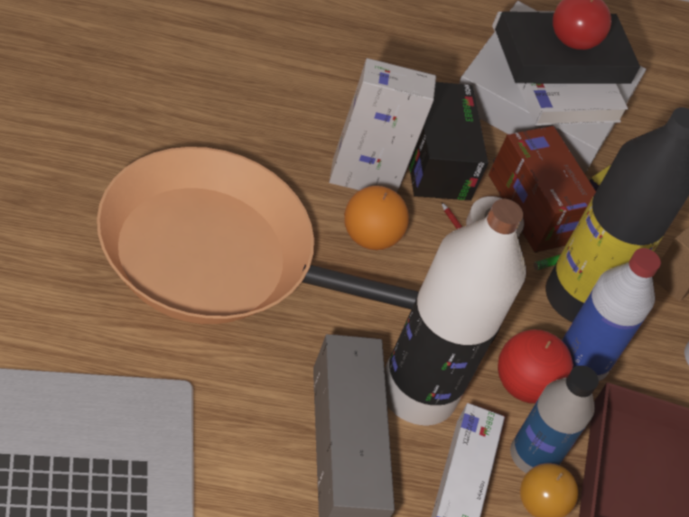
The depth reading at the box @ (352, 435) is 1.5 m.
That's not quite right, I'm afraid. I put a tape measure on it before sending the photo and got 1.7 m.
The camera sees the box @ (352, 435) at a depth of 1.7 m.
